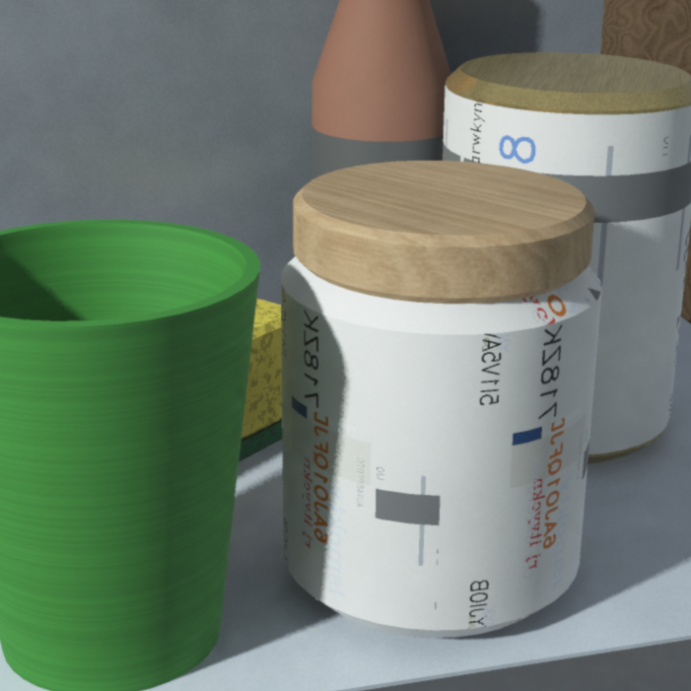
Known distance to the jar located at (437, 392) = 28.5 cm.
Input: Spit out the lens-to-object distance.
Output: 28.5 cm.
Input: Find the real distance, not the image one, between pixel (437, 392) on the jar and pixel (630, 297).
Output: About 11.4 cm.
